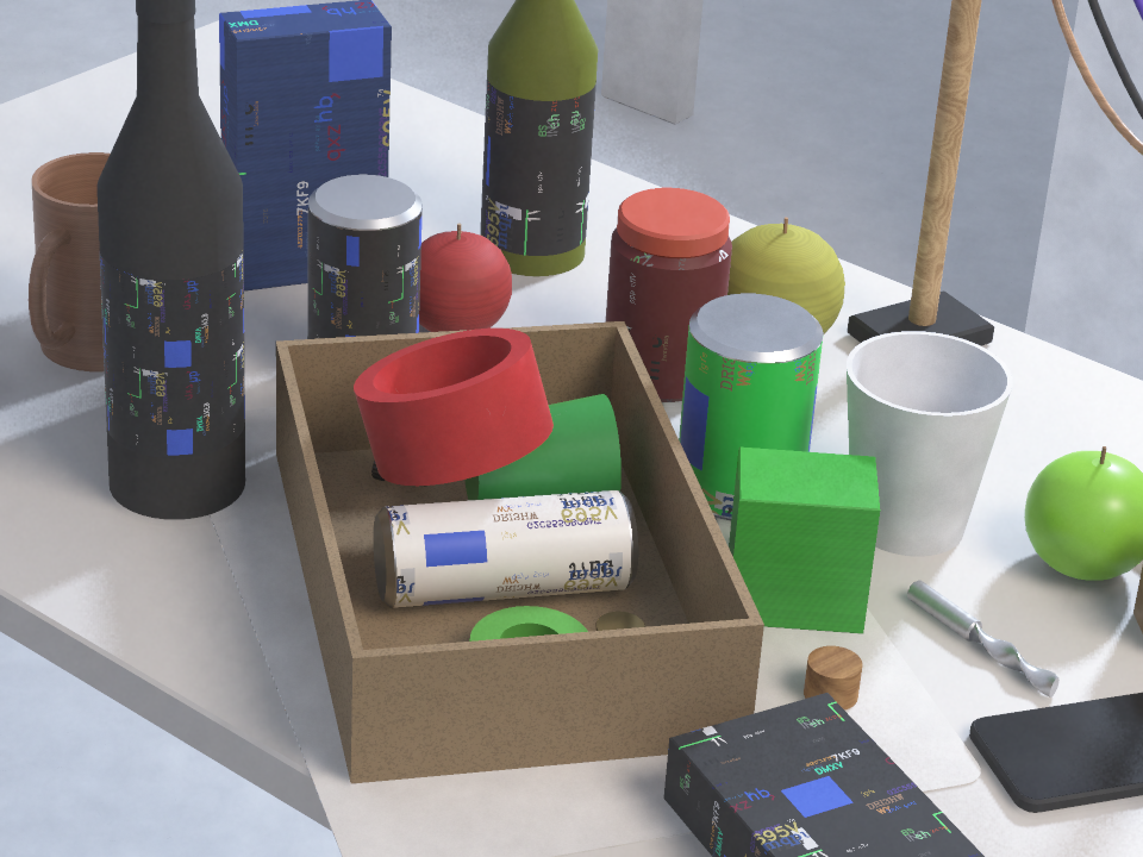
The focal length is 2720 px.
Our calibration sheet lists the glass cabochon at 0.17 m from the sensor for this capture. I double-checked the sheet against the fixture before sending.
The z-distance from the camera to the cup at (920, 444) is 1.5 m.
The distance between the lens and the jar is 1.6 m.
